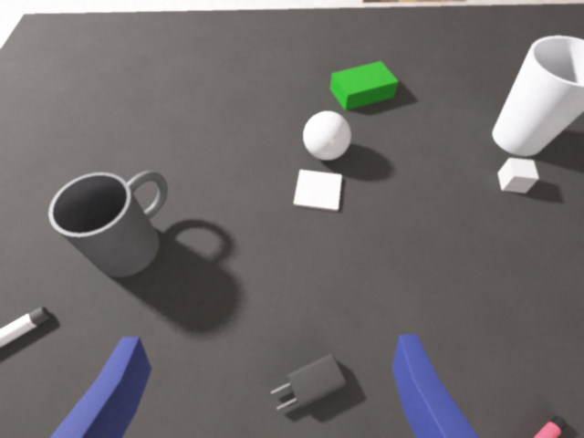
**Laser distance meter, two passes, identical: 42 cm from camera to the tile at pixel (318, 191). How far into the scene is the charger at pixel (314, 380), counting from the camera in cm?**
30

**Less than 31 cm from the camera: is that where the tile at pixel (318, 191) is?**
No

